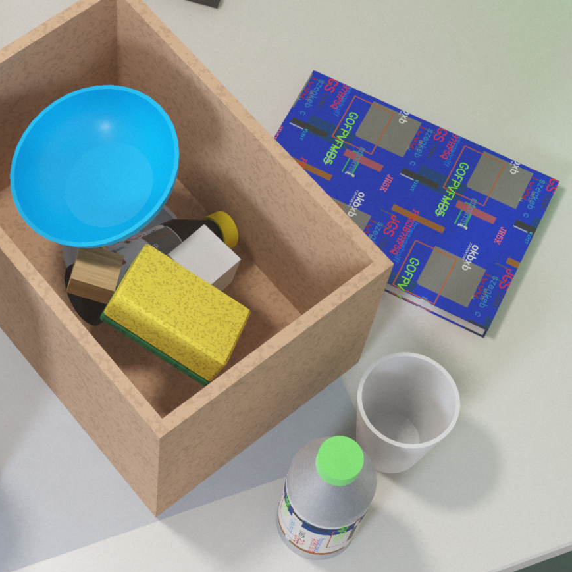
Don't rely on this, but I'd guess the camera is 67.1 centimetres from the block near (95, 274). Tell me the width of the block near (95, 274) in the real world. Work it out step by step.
Depth ≈ 102.4 cm
Opposite edges: (73, 267), (117, 280)
Apparent span = √((117 − 73)² + (280 − 267)²) = 46 px
Focal length ≈ 1470 px
Actual span = depth × apparent span ÷ focal length = 102.4 × 46 ÷ 1470 = 3.2 cm
